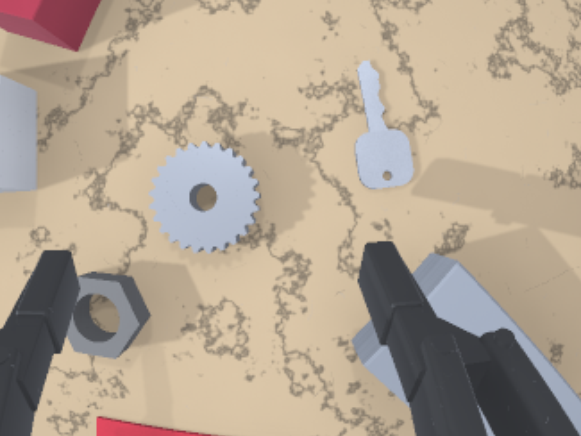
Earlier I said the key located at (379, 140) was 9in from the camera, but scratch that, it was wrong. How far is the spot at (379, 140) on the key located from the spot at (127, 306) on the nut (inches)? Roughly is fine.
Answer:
5in
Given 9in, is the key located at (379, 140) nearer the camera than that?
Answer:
yes
